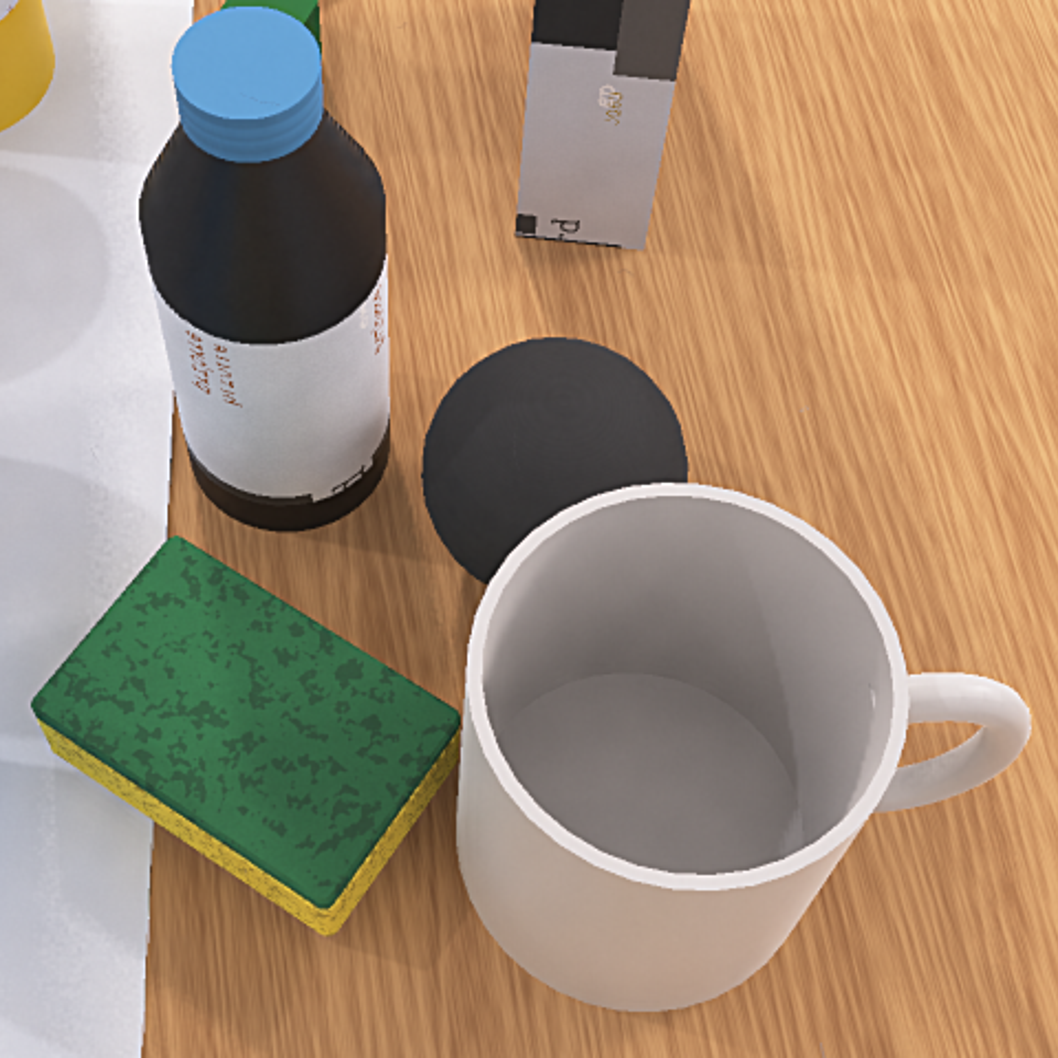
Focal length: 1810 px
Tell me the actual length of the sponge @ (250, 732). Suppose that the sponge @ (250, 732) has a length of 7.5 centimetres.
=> 7.5 centimetres.
